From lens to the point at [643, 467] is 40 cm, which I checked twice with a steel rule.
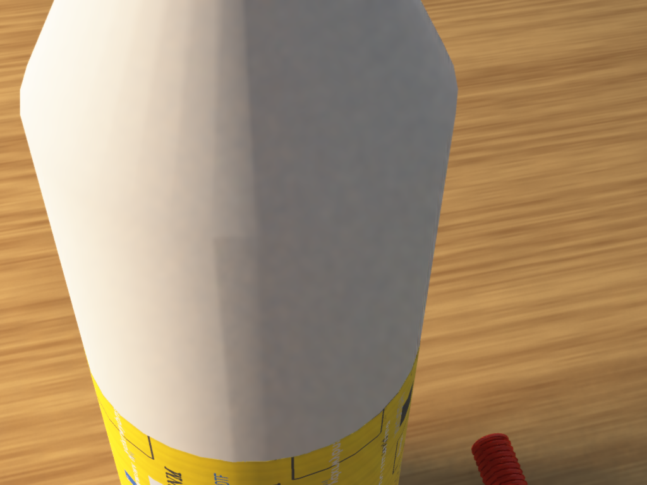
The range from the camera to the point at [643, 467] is 40 cm.
